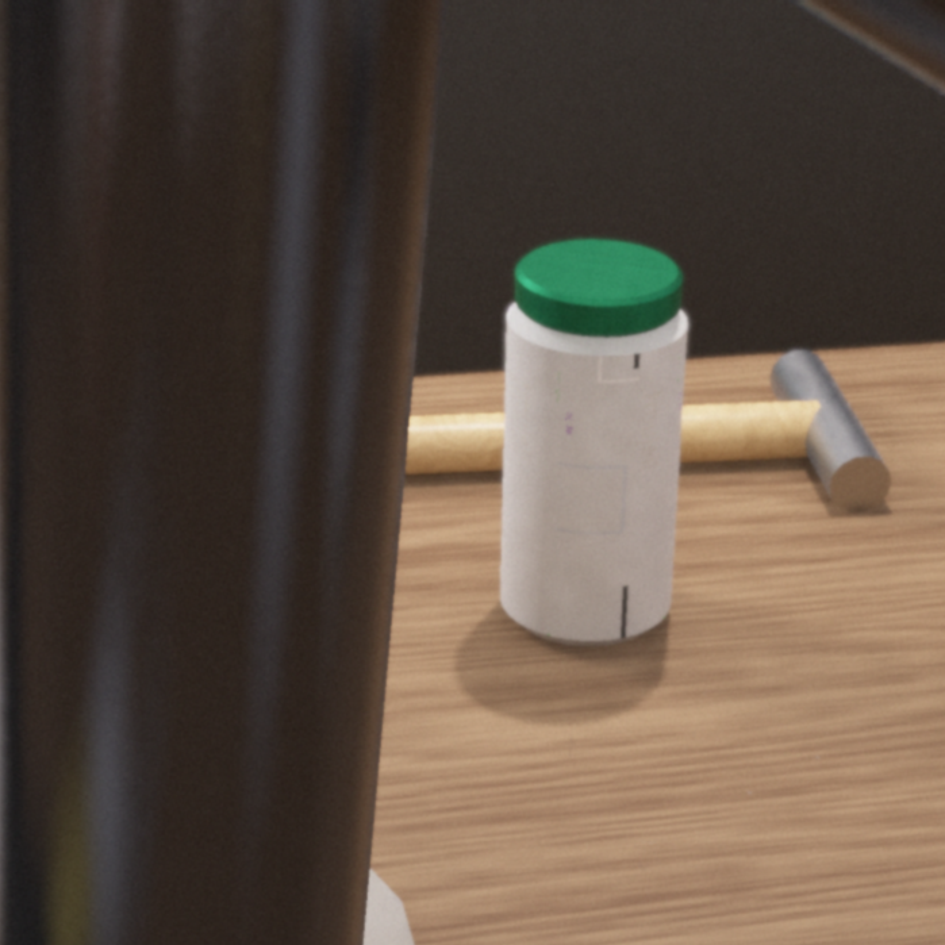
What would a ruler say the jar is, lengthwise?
6 inches

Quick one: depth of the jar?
36.1 inches

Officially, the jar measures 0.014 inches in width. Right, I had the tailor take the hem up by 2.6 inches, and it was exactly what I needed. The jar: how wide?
0.014 inches can't be right. It looks like about 2.5 inches.

